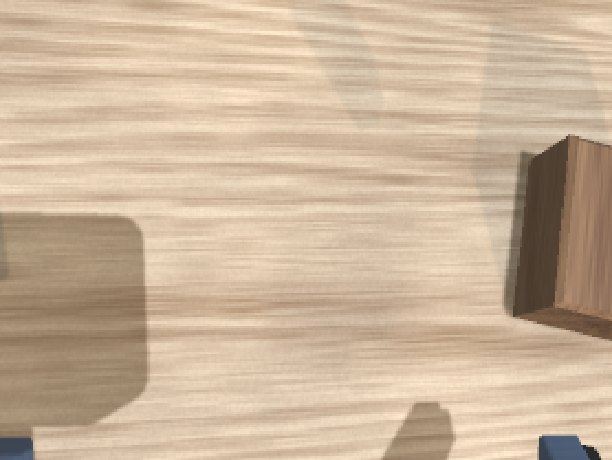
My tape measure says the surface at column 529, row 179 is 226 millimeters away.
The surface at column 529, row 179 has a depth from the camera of 226 millimeters.
